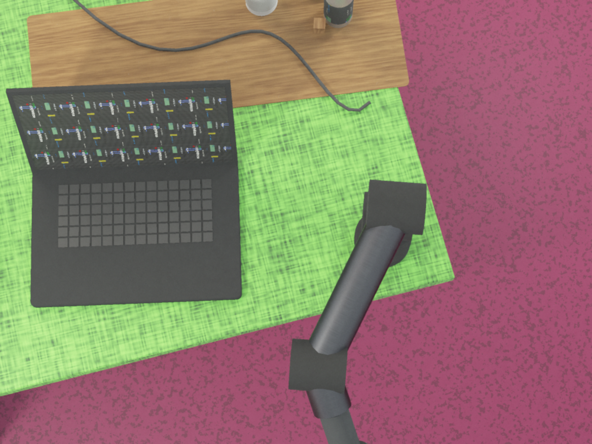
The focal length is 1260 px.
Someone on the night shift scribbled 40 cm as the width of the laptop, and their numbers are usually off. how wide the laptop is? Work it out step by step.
Depth ~ 216.9 cm
Edges: (32, 197), (238, 189)
Span in the image = sqrt((238 - 32)**2 + (197 - 189)**2) = 206 px
Actual span = depth * span in the image / focal length = 216.9 * 206 / 1260 = 35.5 cm
